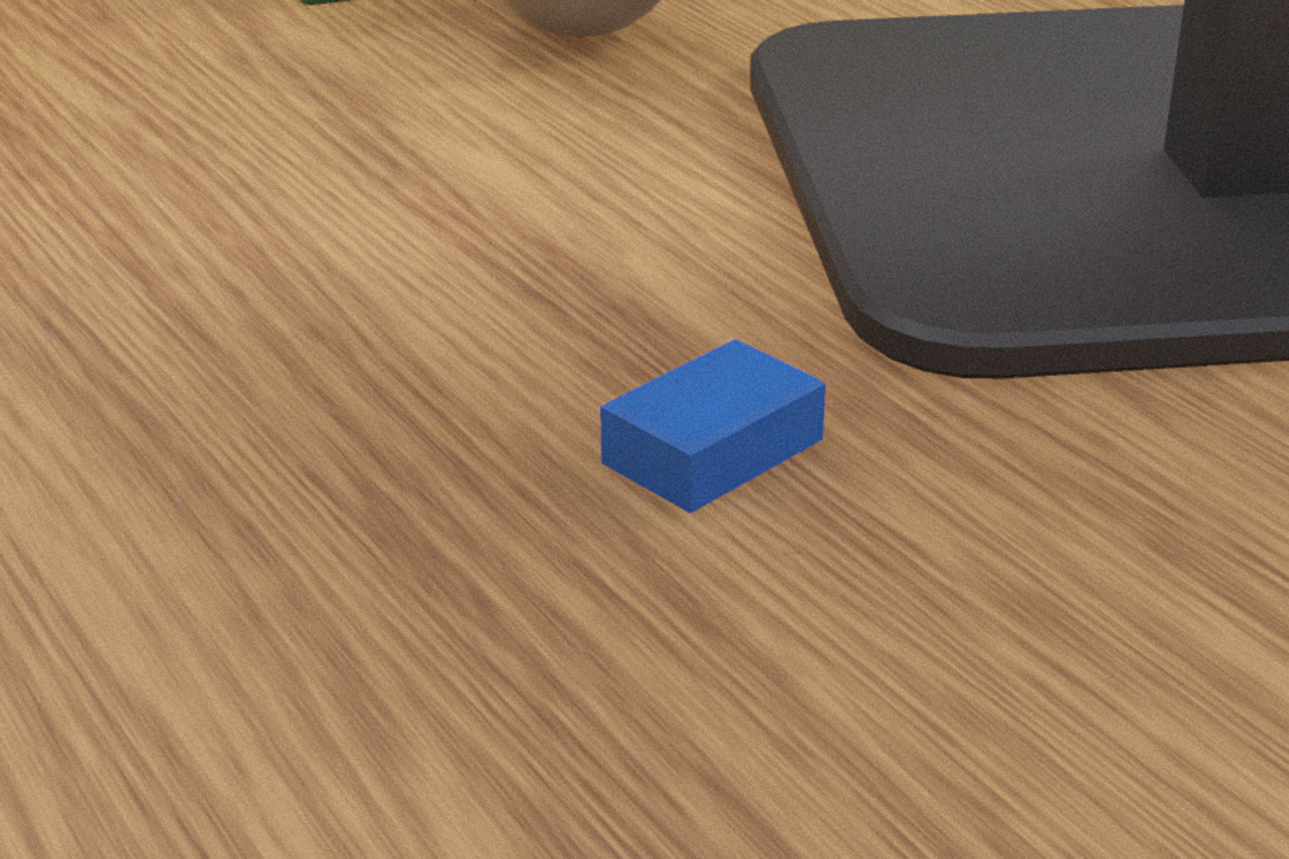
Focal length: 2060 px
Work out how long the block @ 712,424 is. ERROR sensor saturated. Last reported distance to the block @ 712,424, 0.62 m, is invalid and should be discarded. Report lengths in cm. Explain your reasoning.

Distance ≈ 36.2 cm
Edge pixels: (620, 472), (813, 375)
Apparent size = √((813 - 620)² + (472 - 375)²) = 216 px
Actual size = distance · apparent size / focal length = 36.2 · 216 / 2060 = 3.8 cm
